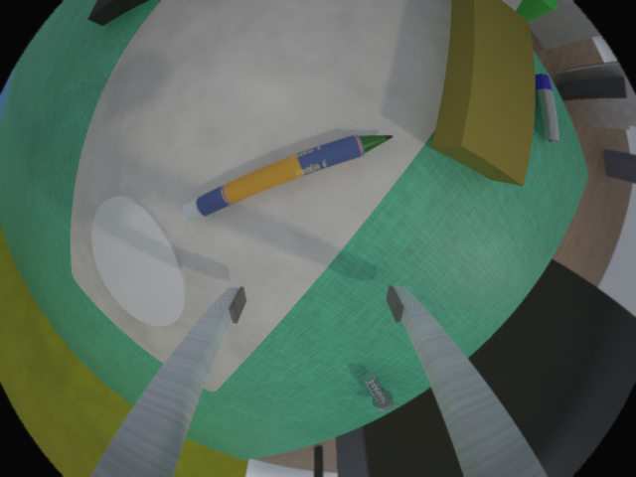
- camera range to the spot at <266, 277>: 12cm
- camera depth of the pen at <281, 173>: 9cm
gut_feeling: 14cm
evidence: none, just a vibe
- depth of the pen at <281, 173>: 9cm
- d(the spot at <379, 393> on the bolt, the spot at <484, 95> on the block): 20cm
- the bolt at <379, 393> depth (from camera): 14cm
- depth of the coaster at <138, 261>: 11cm
